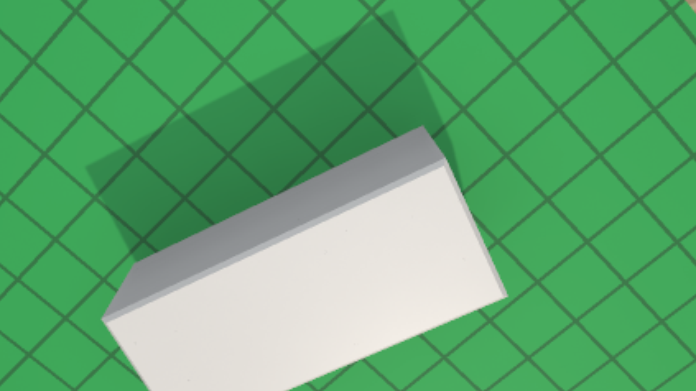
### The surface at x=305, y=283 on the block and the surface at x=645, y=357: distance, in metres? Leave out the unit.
0.124

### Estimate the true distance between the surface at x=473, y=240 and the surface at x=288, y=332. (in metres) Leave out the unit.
0.052

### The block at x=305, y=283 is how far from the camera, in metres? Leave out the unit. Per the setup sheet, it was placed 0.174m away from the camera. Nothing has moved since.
0.174

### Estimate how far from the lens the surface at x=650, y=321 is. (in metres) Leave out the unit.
0.226

